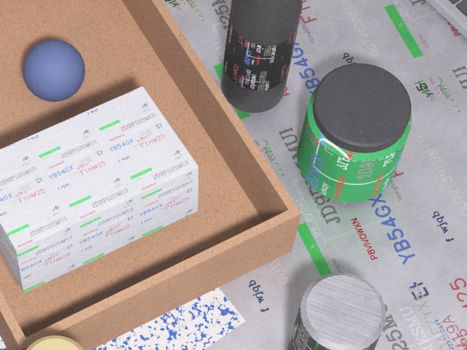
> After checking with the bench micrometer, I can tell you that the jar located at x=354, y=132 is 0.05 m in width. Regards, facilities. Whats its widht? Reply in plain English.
According to the information above, 0.05 m.
